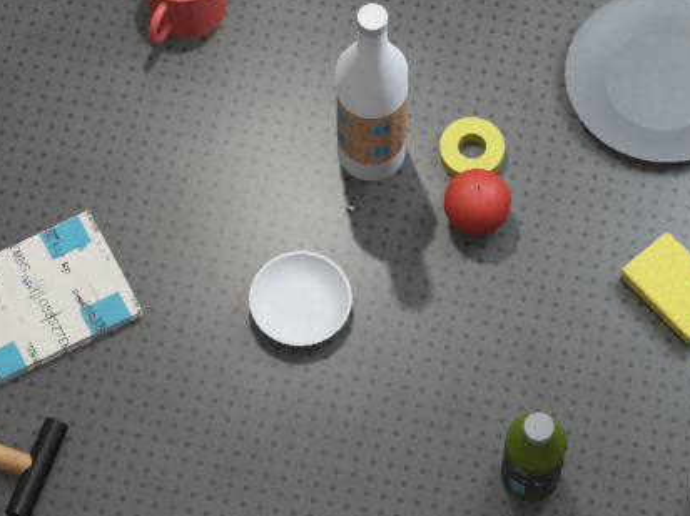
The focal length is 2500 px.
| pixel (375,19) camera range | 2.52 metres |
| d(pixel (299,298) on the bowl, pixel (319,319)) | 0.03 metres |
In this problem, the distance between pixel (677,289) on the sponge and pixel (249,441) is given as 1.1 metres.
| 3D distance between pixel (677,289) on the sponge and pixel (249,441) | 1.1 metres |
